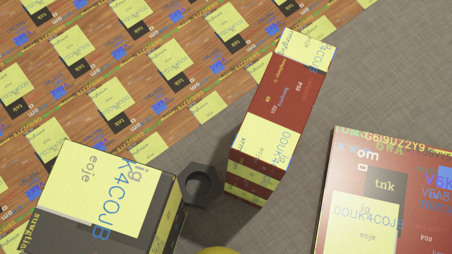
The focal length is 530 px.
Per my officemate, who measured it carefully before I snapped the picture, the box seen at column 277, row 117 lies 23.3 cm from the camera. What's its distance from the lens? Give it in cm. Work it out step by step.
Depth = 23.3 cm (given)
Answer: 23.3 cm
